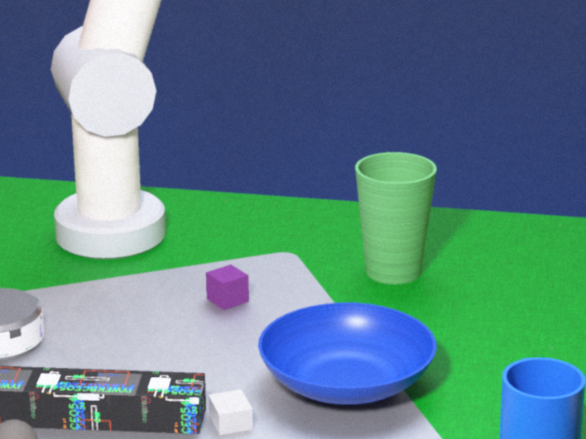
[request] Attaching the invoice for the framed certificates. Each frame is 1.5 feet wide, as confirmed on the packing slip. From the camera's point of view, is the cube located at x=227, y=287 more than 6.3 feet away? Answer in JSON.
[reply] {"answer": false}
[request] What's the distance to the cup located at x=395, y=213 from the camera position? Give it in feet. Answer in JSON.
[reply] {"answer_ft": 5.4}
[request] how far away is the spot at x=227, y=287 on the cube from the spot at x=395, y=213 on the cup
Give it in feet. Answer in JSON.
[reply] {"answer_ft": 0.6}
